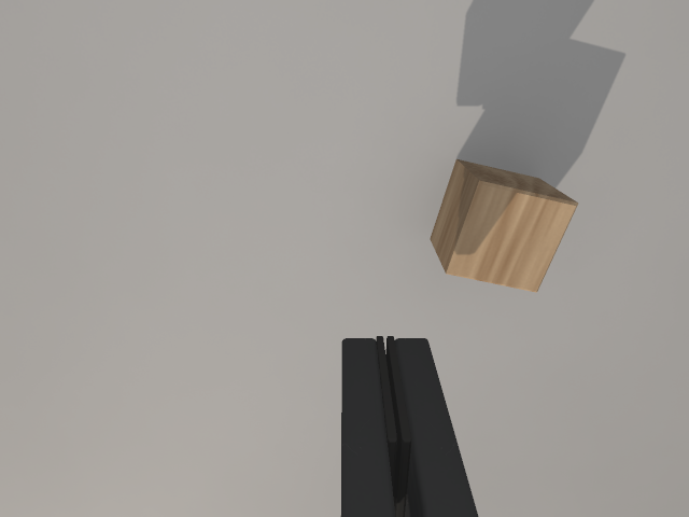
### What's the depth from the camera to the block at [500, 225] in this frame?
12.2 cm

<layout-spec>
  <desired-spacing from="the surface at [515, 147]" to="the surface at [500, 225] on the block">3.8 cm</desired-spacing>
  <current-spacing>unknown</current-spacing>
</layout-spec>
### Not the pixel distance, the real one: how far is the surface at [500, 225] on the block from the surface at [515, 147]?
3.5 cm

